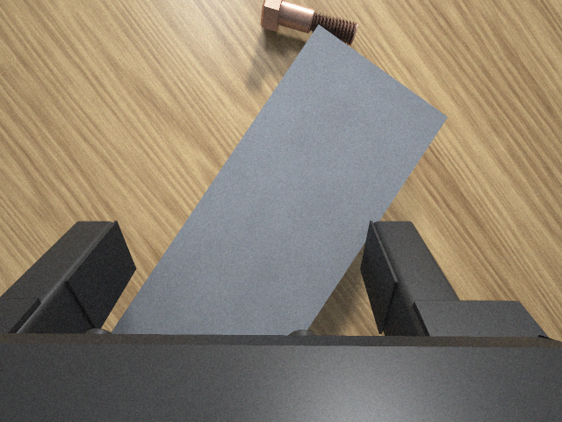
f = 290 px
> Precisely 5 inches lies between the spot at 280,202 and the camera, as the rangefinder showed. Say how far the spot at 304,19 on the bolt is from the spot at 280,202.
4 inches.
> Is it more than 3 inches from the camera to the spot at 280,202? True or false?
True.
